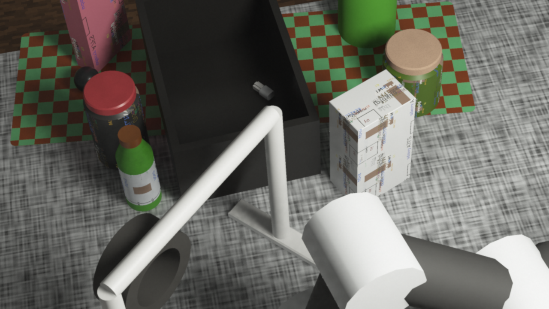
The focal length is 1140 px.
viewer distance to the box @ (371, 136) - 1.47 m.
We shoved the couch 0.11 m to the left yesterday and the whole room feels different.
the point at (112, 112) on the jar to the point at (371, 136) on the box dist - 0.35 m.
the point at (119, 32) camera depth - 1.76 m.
